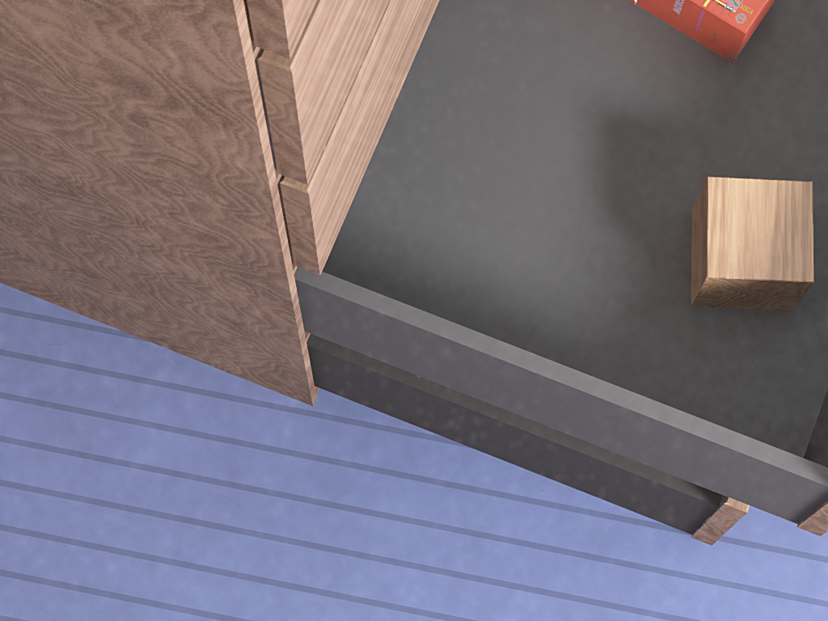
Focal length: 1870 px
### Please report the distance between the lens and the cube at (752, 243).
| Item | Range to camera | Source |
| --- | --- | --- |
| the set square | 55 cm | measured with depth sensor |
Approx. 89 cm.

